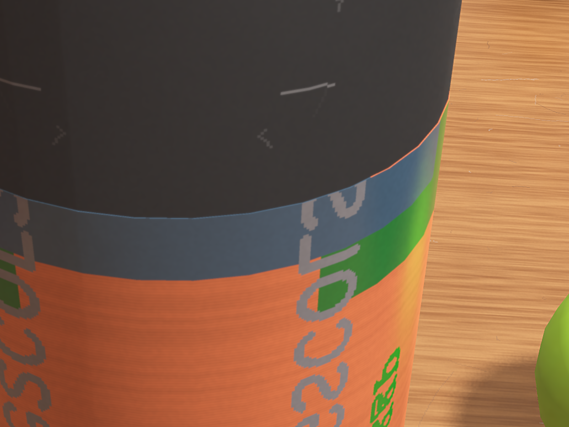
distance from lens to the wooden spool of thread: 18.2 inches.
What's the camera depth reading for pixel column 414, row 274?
about 6.4 inches
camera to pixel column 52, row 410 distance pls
about 6 inches
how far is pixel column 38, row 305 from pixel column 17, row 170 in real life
about 0.8 inches
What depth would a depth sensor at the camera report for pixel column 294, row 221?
about 5.3 inches
